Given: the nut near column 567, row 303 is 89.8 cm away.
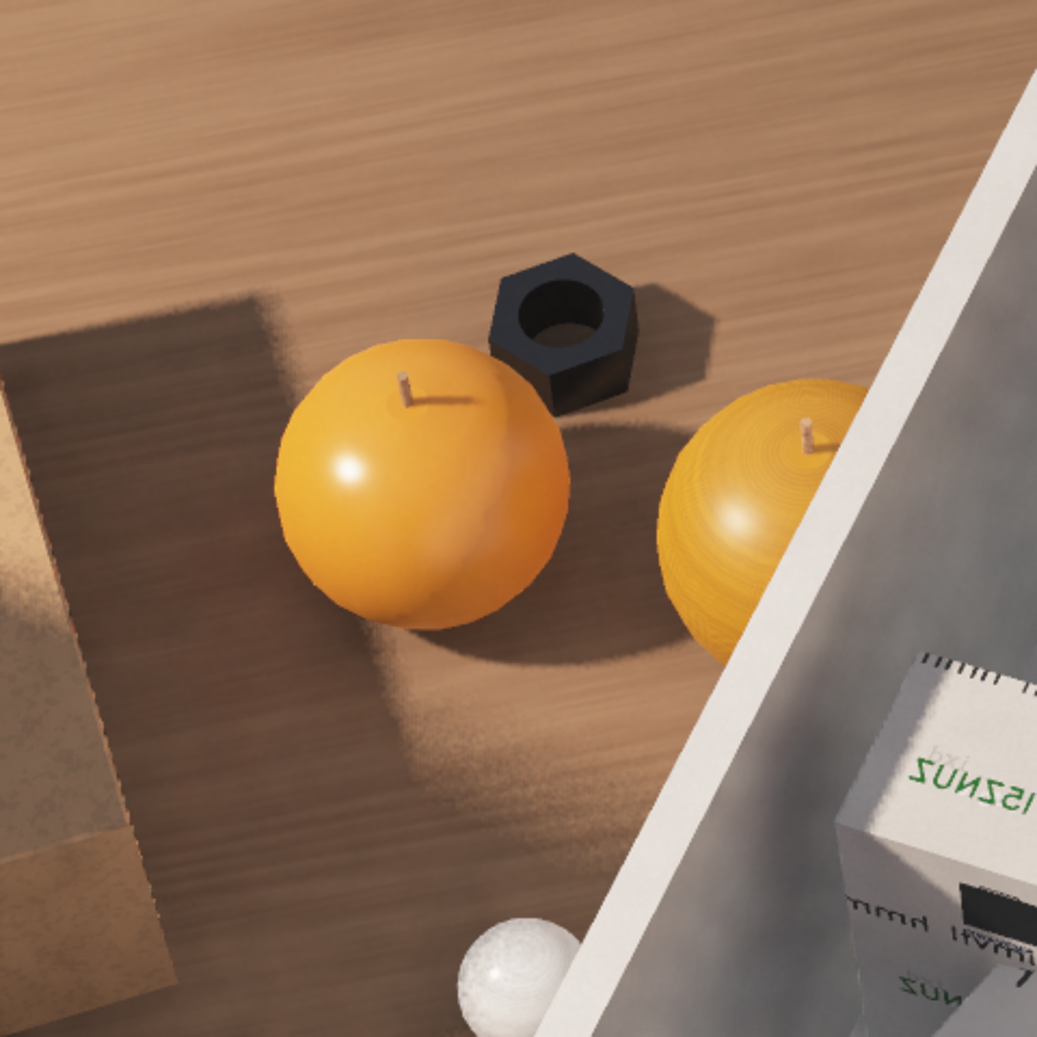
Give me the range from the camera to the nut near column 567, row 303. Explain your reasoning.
Depth ~ 89.8 cm (as stated)
Answer: 89.8 cm
